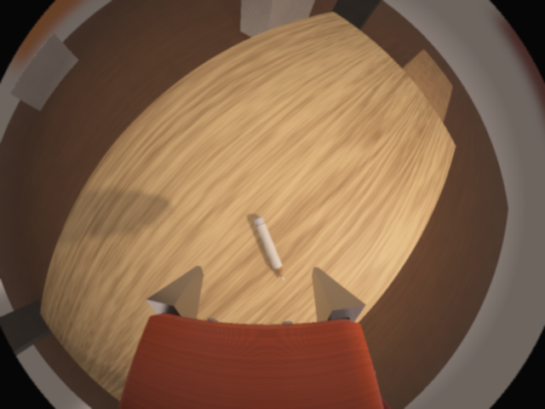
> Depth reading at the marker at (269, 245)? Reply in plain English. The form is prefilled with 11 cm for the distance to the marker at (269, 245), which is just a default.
The marker at (269, 245) is at a depth of 23 cm.
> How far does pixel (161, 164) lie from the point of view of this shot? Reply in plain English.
Pixel (161, 164) has a depth from the camera of 22 cm.
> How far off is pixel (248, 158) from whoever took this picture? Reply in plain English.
Pixel (248, 158) is at a depth of 24 cm.
